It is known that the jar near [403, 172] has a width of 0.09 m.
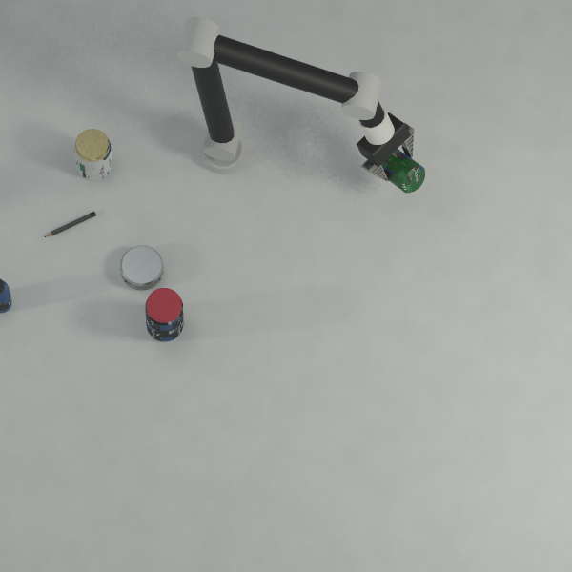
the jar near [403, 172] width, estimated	0.09 m
